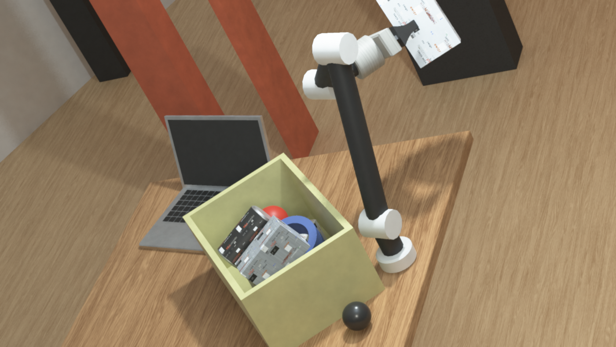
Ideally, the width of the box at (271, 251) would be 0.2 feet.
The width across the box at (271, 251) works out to 0.3 feet.
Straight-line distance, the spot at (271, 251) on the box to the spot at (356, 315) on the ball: 0.7 feet.
